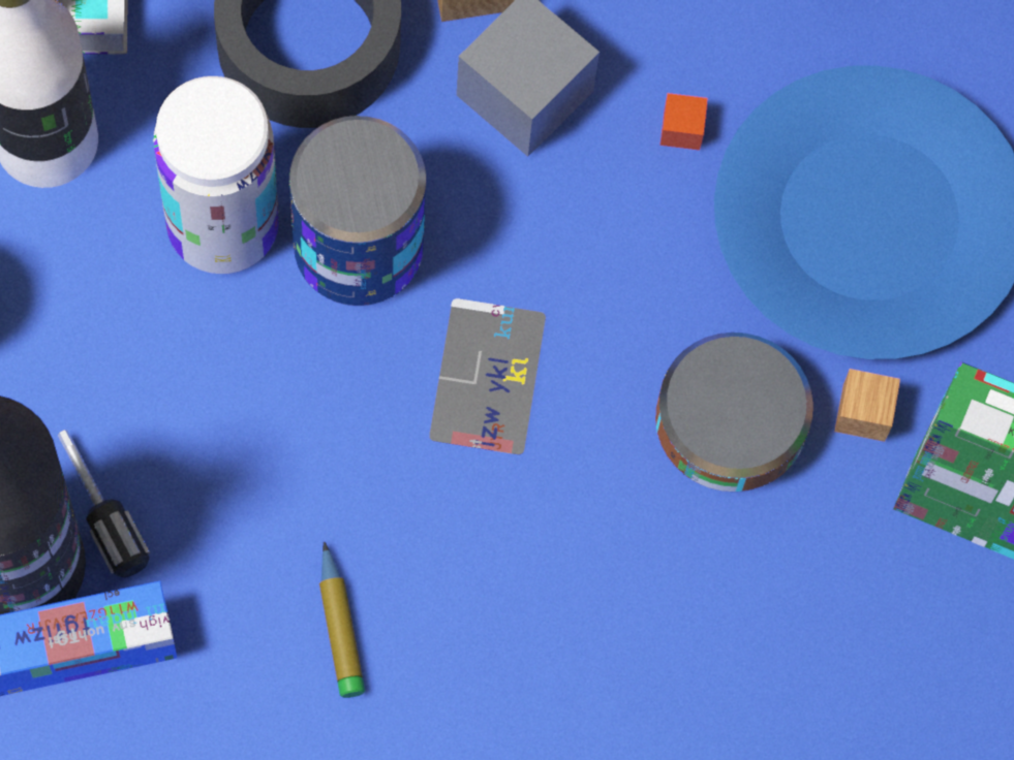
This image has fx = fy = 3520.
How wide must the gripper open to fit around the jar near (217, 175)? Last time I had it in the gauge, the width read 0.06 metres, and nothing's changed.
0.06 metres

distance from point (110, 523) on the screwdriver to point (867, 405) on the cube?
~0.41 metres

